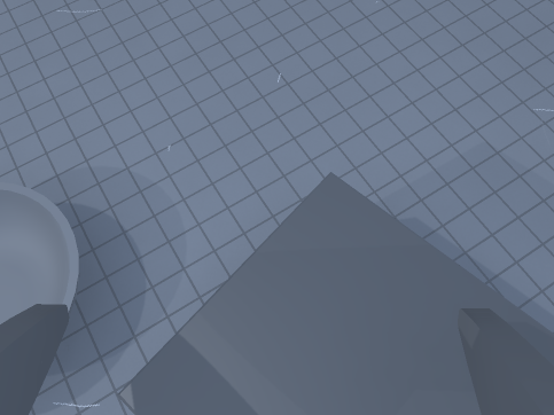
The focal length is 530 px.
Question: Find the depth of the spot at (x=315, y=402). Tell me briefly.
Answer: Estimated at 13 cm.

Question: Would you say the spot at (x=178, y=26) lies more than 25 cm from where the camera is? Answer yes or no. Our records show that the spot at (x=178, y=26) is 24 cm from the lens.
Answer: No

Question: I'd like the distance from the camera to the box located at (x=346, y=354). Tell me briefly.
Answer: 13 cm from the camera.

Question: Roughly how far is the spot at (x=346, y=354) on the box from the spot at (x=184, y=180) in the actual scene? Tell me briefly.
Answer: I get 10 cm.

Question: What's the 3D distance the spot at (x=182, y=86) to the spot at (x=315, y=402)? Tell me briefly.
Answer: I get 15 cm.

